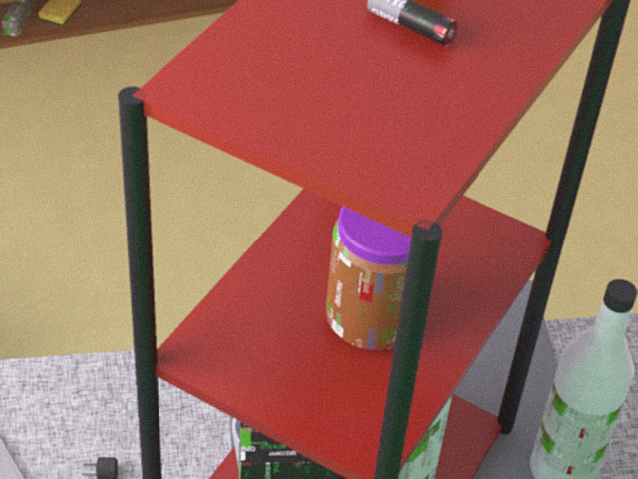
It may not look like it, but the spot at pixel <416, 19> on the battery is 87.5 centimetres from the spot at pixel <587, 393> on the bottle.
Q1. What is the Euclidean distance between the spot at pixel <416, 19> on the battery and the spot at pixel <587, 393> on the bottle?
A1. 87.5 centimetres.

